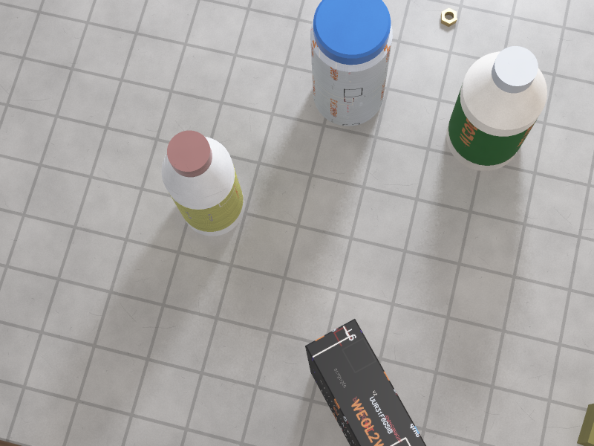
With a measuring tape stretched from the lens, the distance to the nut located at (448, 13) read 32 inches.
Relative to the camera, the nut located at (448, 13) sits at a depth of 32 inches.
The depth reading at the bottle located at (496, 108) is 26.5 inches.
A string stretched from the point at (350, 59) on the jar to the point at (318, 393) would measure 10.4 inches.
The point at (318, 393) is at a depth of 29.1 inches.
